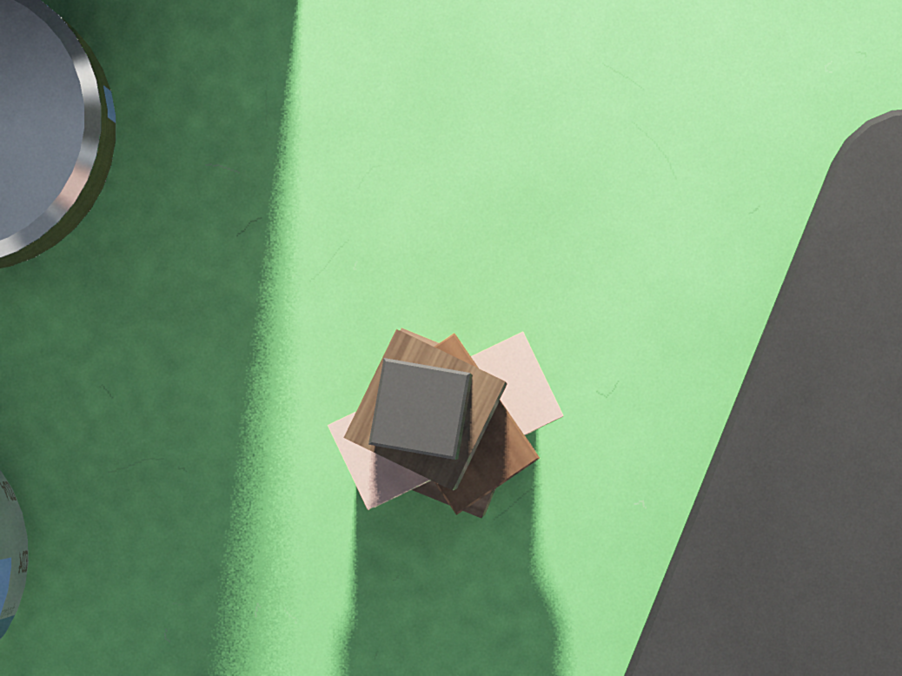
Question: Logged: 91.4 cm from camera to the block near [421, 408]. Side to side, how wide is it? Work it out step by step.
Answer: Distance from the camera ≈ 91.4 cm (your figure)
Edges: (376, 401), (465, 416)
Span in pixels = √((465 - 376)² + (416 - 401)²) = 90 px
Focal length ≈ 2690 px
True span = distance from the camera · span in pixels / focal length = 91.4 · 90 / 2690 = 3.1 cm
